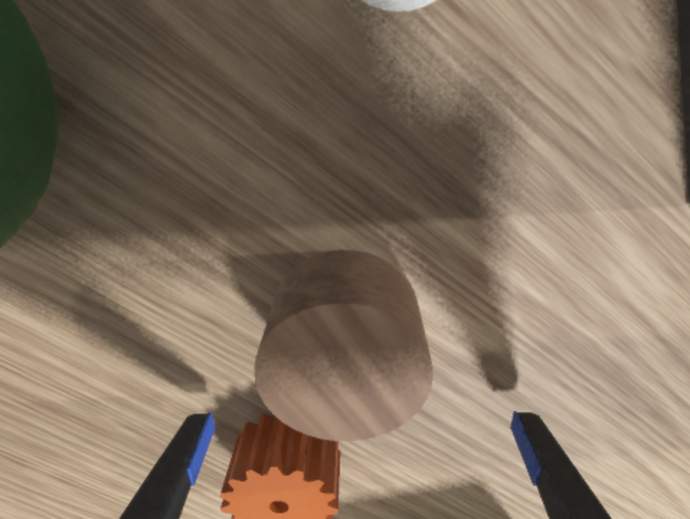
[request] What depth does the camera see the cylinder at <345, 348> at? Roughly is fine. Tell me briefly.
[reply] Approximately 4 inches.
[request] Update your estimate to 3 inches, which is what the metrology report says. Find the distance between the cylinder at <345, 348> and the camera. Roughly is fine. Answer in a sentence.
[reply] That's 3 inches.
